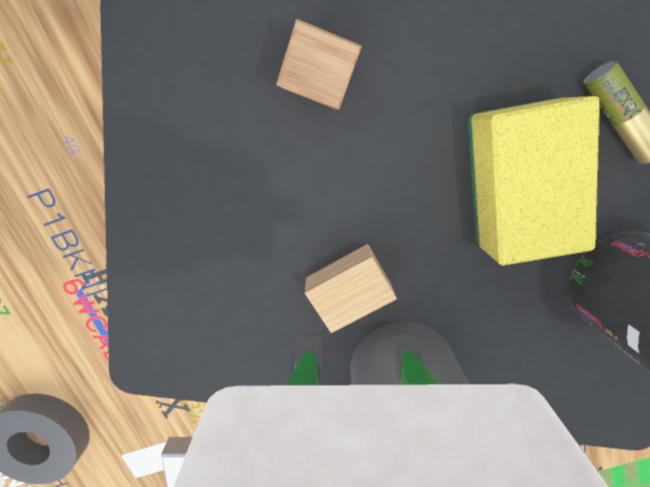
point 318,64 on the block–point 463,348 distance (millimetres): 225
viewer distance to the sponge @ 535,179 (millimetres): 224
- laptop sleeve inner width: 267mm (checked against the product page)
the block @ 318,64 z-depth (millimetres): 204
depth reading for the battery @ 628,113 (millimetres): 235
